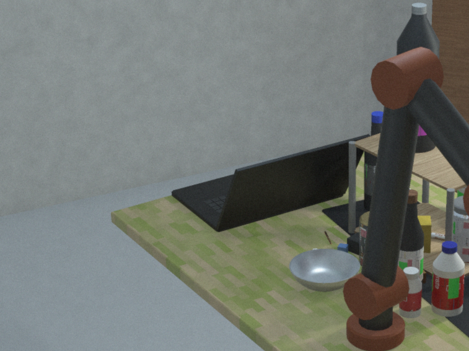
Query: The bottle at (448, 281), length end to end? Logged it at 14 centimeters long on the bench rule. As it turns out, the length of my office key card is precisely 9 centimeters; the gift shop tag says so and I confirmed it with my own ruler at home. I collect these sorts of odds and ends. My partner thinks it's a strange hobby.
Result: 14 centimeters
